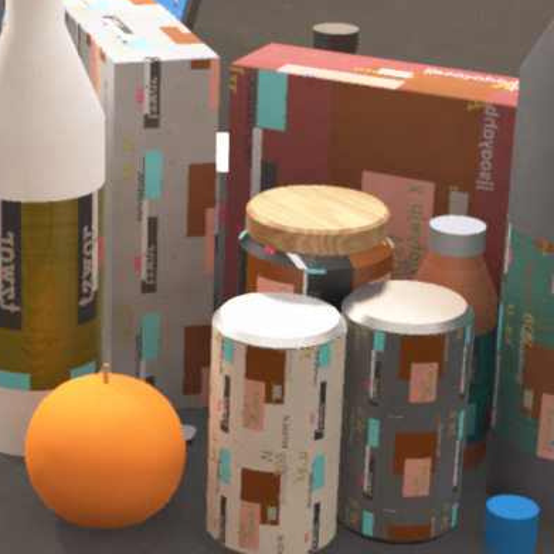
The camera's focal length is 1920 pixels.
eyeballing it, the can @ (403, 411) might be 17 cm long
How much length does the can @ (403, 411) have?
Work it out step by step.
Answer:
Distance ≈ 98.0 cm
Endpoints: (401, 544), (408, 281)
Span in the image = √((408 − 401)² + (544 − 281)²) = 263 px
True span = distance × span in the image ÷ focal length = 98.0 × 263 ÷ 1920 = 13.4 cm
